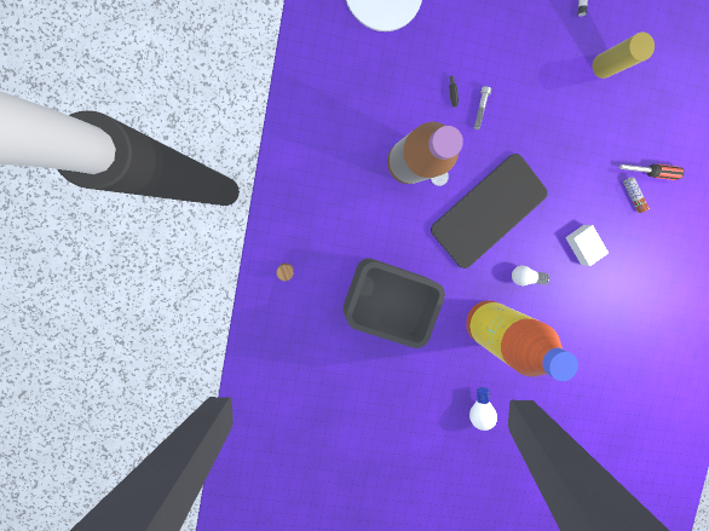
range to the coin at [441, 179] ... 56.2 centimeters
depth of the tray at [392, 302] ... 57.3 centimeters
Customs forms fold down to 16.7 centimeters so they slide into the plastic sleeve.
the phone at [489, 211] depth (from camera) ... 56.8 centimeters
